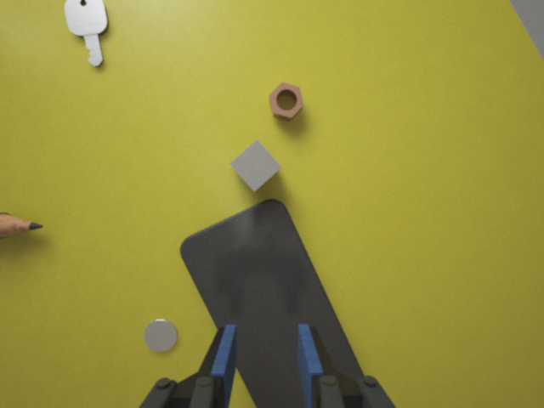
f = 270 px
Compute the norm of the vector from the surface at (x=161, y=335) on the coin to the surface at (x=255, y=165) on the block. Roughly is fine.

about 13 cm

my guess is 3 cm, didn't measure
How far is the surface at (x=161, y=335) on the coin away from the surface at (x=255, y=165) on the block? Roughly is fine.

about 13 cm

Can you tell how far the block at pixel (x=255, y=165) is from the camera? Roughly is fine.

about 15 cm

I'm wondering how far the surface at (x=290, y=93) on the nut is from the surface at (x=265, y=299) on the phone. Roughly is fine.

about 13 cm

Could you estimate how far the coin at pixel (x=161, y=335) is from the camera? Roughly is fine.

about 18 cm

